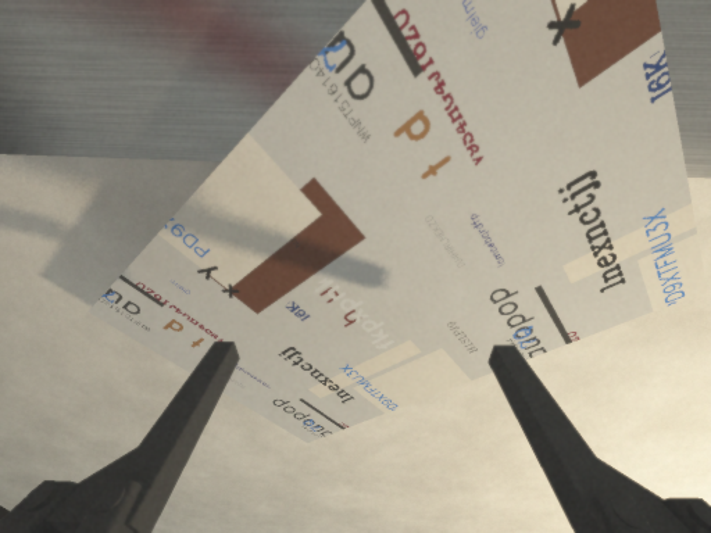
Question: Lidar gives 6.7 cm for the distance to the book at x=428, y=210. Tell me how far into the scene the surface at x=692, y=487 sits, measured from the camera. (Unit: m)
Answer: 0.167 m

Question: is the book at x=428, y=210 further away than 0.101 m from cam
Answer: No

